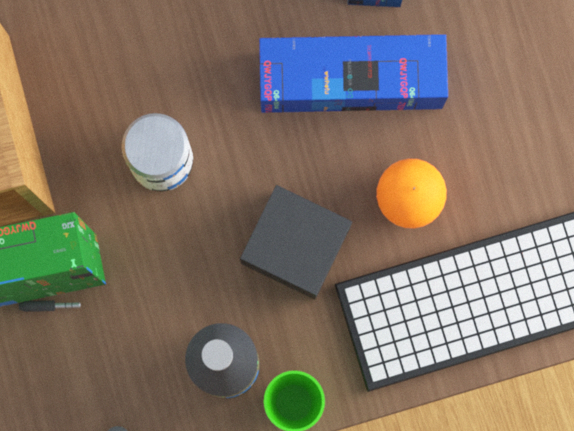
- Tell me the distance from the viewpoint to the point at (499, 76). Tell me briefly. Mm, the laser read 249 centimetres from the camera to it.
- In camera coordinates, the point at (499, 76) has a depth of 249 centimetres.
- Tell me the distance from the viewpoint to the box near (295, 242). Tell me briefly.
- Along the camera's viewing axis, the box near (295, 242) is 238 centimetres out.
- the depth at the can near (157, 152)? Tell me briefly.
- The distance between the lens and the can near (157, 152) is 234 centimetres.
